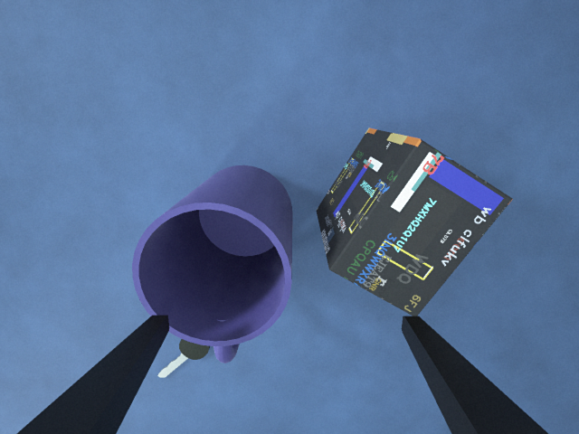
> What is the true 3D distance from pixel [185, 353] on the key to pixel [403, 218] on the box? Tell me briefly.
Roughly 22.7 cm in a straight line.
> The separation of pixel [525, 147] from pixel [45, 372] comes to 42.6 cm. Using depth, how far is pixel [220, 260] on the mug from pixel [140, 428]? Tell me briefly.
It comes to 20.3 cm.
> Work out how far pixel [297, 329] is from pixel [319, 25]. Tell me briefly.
Straight line: 22.5 cm.
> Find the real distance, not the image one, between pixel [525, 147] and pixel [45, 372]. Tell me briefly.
Using the given value, 42.6 cm.
